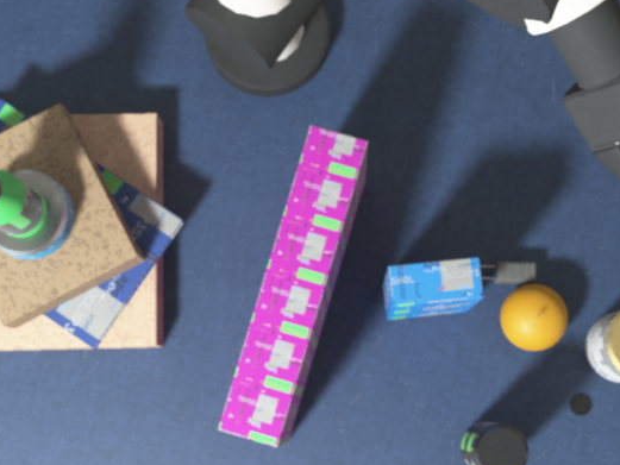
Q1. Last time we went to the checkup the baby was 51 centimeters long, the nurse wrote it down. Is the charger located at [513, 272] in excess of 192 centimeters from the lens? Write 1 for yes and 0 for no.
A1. 0

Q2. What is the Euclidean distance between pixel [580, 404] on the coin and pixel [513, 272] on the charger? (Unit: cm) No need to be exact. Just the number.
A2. 16

